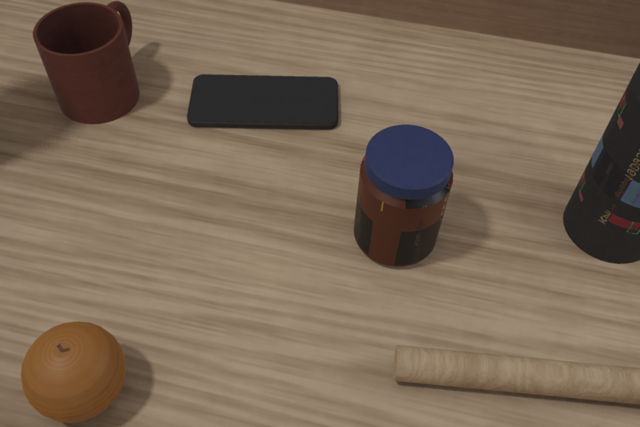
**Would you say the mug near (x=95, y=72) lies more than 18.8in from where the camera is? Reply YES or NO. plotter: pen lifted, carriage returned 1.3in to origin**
YES

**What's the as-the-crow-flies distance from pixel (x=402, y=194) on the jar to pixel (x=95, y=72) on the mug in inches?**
roughly 11.9in

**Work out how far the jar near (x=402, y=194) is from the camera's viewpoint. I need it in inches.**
roughly 18.3in

